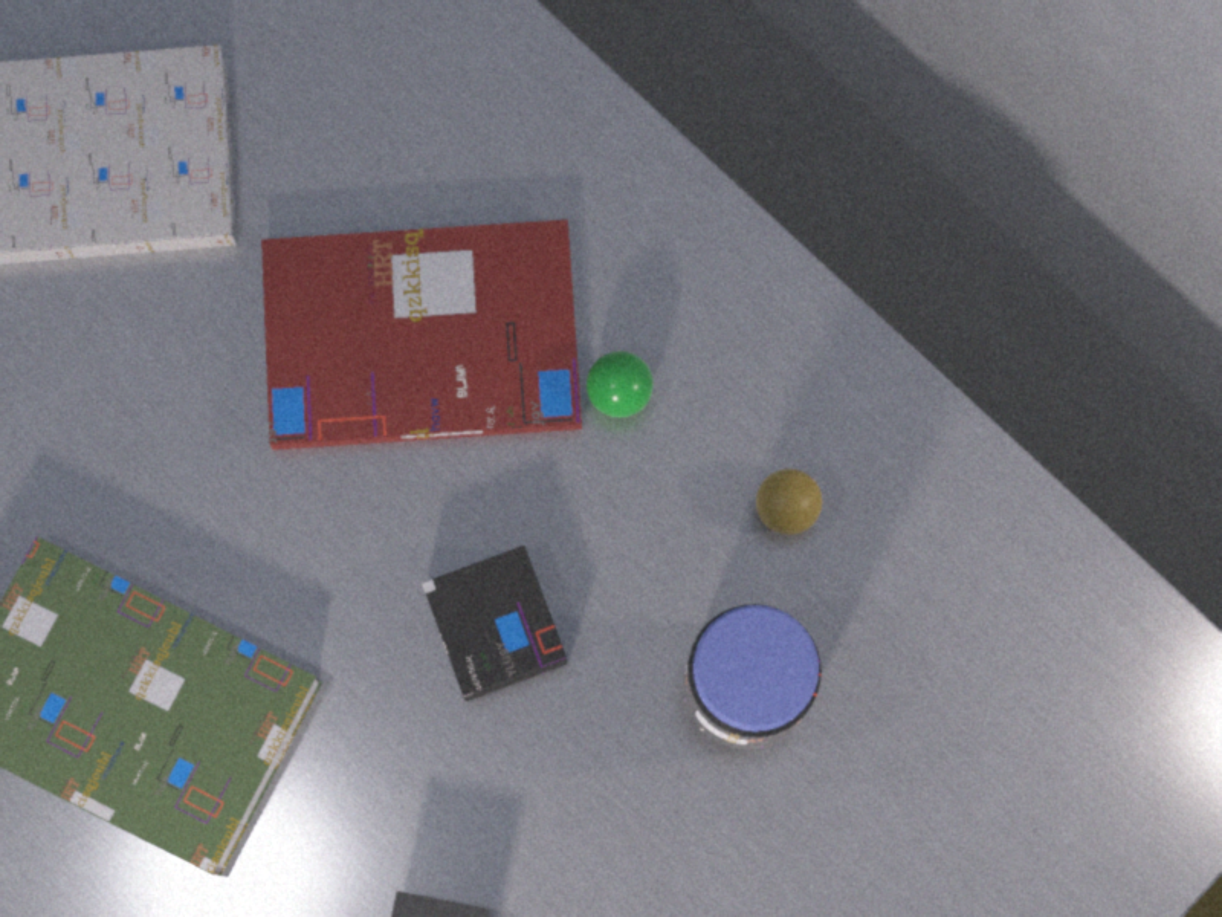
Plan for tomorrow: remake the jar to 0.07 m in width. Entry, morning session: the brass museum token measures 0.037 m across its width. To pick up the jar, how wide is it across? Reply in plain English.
The jar has a width of 0.08 m.
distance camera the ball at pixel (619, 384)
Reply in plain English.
Measured from the camera, the ball at pixel (619, 384) is 1.5 m away.
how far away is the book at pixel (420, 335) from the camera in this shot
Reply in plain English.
Relative to the camera, the book at pixel (420, 335) sits at a depth of 1.53 m.
